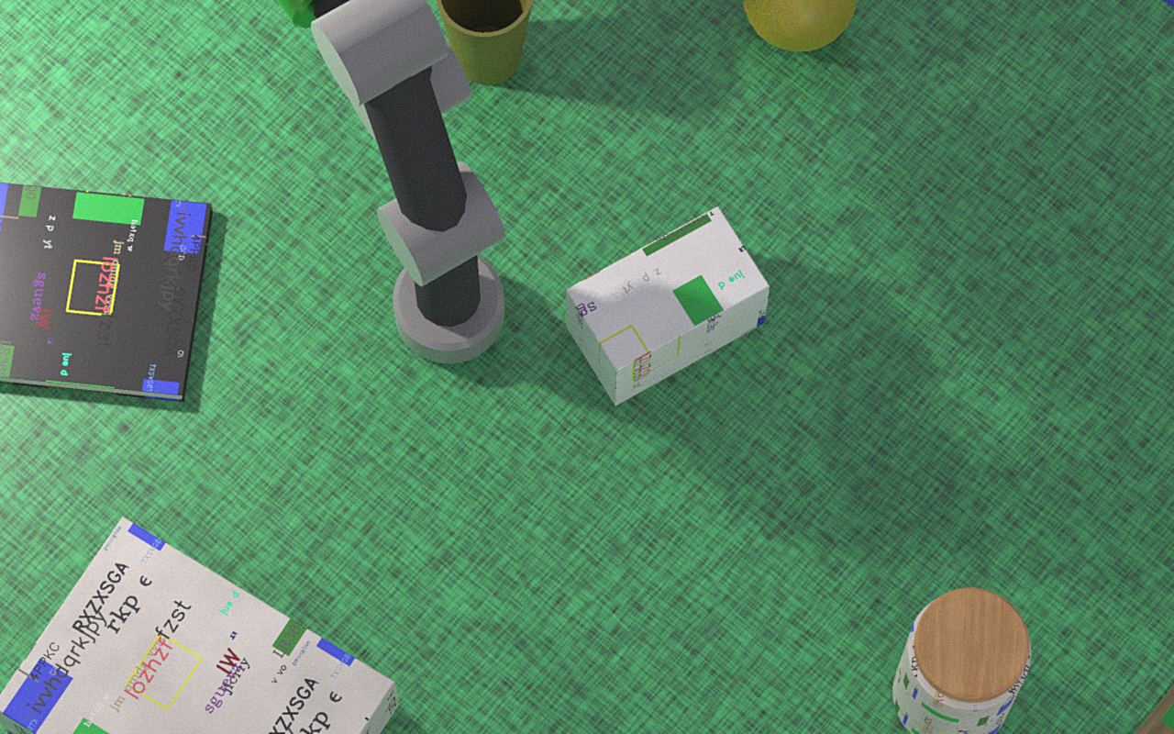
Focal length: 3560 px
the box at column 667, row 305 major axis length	13 centimeters
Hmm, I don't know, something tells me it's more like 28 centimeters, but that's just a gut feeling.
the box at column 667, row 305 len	13 centimeters
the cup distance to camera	244 centimeters
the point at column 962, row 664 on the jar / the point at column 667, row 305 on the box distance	33 centimeters
